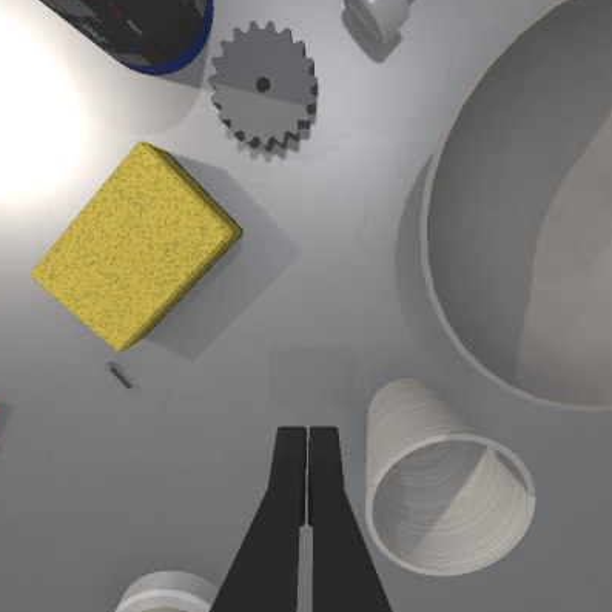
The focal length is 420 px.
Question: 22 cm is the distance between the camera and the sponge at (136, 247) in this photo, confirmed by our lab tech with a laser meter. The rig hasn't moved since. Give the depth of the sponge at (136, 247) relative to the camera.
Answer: 22 cm

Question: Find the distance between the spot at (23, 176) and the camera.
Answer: 24.9 cm

